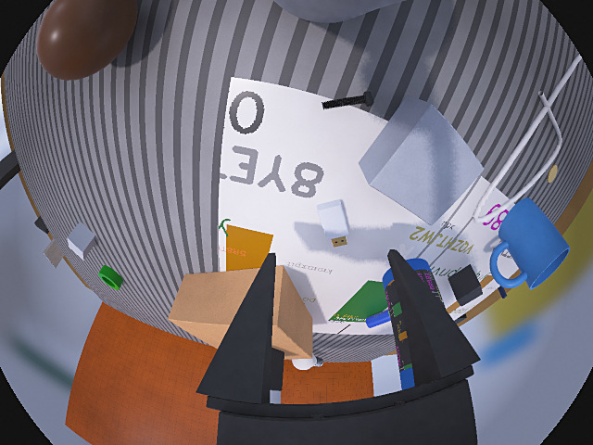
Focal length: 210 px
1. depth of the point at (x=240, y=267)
around 207 mm
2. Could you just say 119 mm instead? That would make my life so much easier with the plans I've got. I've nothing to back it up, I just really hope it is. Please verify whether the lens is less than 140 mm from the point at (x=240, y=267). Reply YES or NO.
NO
